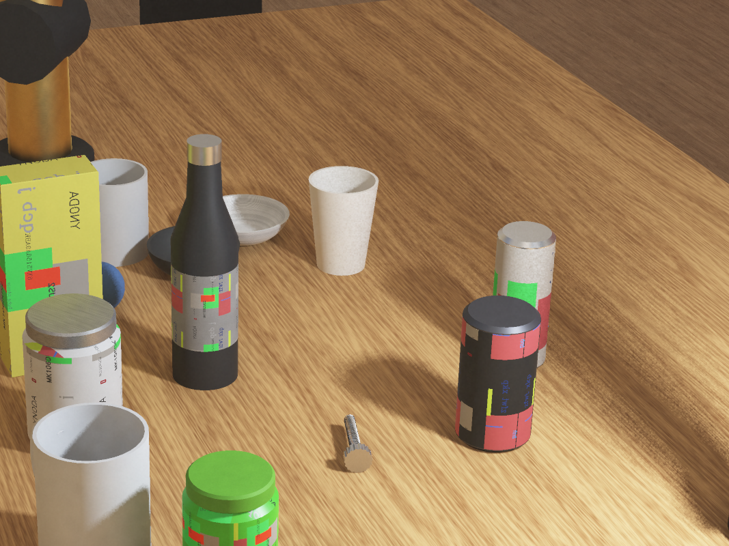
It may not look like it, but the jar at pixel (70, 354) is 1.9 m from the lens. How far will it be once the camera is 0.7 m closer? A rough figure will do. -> 1.2 m
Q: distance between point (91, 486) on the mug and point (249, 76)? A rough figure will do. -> ~1.4 m
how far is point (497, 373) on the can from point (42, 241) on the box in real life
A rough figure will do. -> ~0.5 m
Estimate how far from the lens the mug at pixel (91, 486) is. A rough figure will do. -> ~1.7 m
